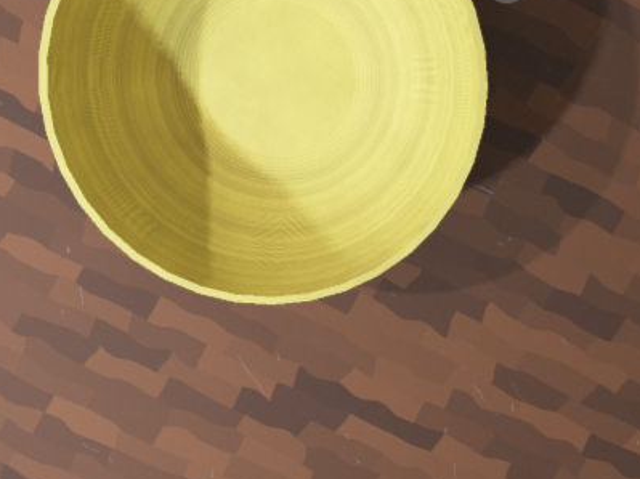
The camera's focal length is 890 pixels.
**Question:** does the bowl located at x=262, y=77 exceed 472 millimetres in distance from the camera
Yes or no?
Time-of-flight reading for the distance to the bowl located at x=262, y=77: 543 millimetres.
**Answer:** yes

